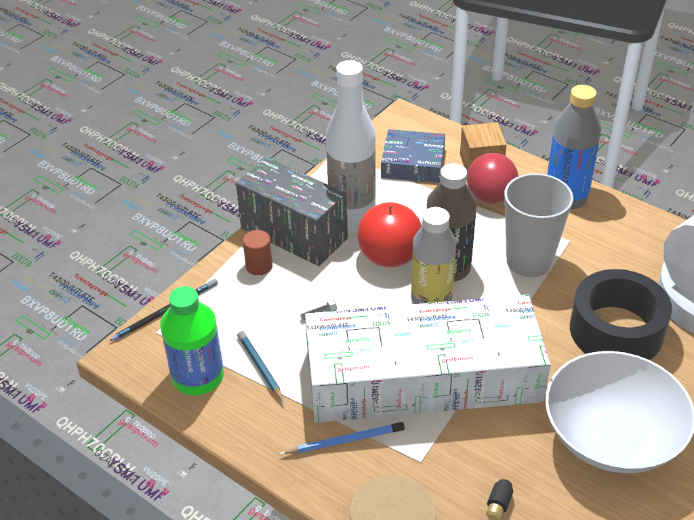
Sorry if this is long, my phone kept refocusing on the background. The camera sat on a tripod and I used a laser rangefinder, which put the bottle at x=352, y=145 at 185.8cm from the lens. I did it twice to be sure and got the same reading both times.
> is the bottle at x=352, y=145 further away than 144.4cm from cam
yes
